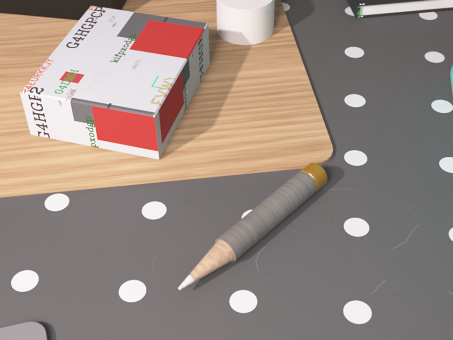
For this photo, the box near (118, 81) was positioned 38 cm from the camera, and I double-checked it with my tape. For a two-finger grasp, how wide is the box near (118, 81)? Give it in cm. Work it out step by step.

Depth ≈ 38.0 cm, as given
Opposite edges: (43, 64), (193, 93)
Span in the image = √((193 - 43)² + (93 - 64)²) = 153 px
Focal length ≈ 720 px
Real span = depth · span in the image / focal length = 38.0 · 153 / 720 = 8.1 cm
